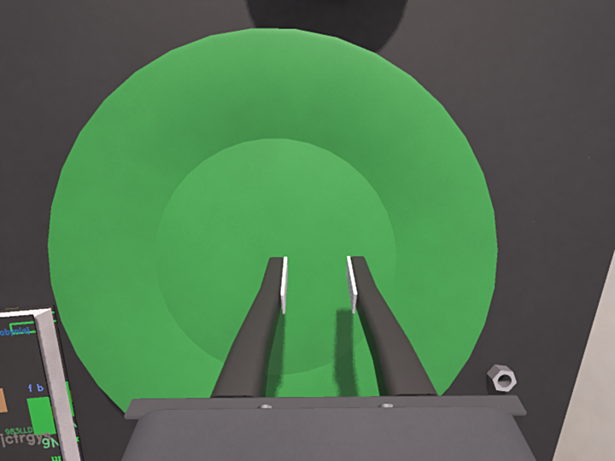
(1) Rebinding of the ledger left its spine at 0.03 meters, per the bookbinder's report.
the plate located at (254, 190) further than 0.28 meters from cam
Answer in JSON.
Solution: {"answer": false}
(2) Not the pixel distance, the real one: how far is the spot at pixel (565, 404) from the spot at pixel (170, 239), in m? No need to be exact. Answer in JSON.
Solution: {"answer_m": 0.26}
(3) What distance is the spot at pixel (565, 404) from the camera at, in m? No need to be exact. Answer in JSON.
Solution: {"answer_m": 0.2}
